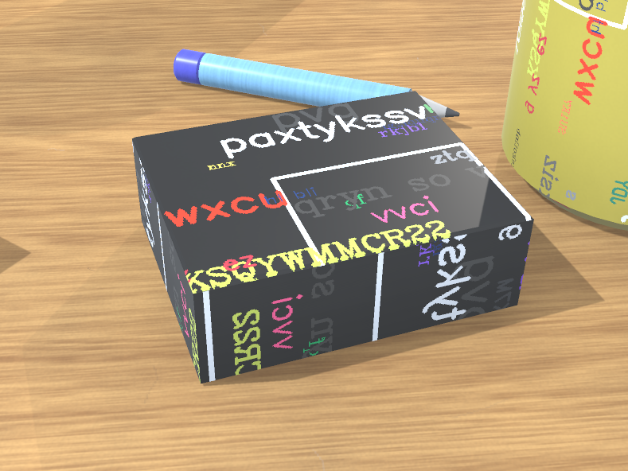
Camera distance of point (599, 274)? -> 25.6 centimeters
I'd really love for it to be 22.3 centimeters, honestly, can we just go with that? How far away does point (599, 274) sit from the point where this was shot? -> 25.6 centimeters
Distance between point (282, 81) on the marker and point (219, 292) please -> 13.5 centimeters
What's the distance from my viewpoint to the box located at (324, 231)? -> 22.1 centimeters
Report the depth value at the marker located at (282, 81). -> 32.3 centimeters
